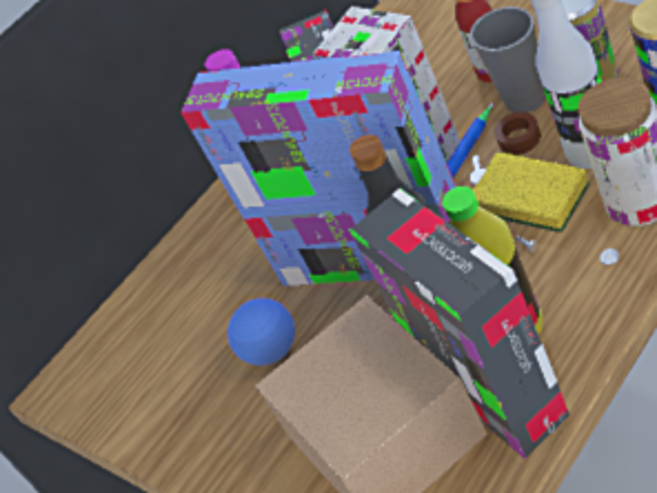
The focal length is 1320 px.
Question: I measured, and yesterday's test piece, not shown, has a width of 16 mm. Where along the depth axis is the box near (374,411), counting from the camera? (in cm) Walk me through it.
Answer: True span ≈ 16.9 cm
Opposite edges: (313, 340), (436, 477)
Span in pixels = √((436 − 313)² + (477 − 340)²) = 184 px
Depth = focal length × true span ÷ span in pixels = 1320 × 16.9 ÷ 184 = 121.2 cm
